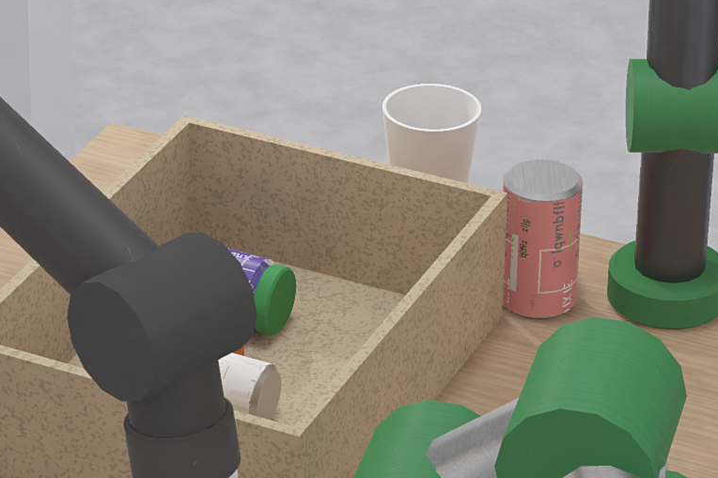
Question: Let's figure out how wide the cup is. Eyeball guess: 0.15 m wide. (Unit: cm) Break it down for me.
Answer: Distance from the camera ~ 305.9 cm
Edge pixels: (384, 121), (476, 137)
Span in pixels = sqrt((476 - 384)**2 + (137 - 121)**2) = 93 px
Focal length ~ 3550 px
True span = distance from the camera * span in pixels / focal length = 305.9 * 93 / 3550 = 8.0 cm
